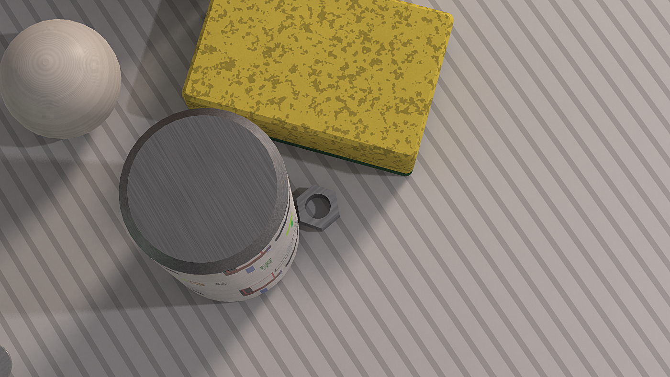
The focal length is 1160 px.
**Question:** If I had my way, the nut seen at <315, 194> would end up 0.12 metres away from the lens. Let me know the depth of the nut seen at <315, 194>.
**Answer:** 0.561 metres

